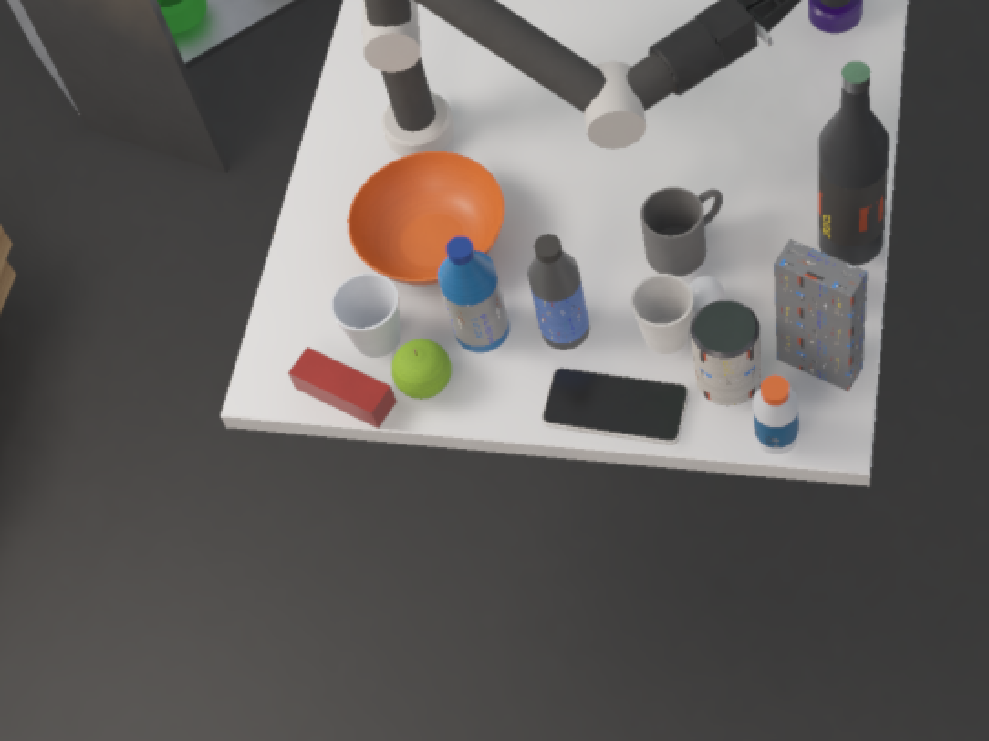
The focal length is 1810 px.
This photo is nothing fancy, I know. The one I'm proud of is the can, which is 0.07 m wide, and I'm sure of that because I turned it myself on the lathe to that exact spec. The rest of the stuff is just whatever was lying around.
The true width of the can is 0.07 m.
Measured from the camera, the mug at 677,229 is 2.14 m away.
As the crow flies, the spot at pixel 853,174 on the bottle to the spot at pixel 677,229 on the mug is 0.27 m.
